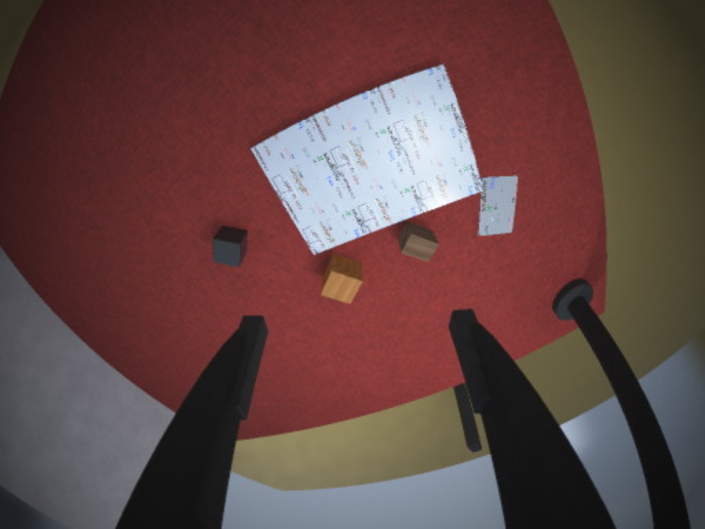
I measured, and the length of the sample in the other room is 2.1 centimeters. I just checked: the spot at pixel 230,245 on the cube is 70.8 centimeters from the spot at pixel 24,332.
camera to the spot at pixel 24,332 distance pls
40.8 centimeters
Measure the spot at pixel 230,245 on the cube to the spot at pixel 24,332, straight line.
70.8 centimeters
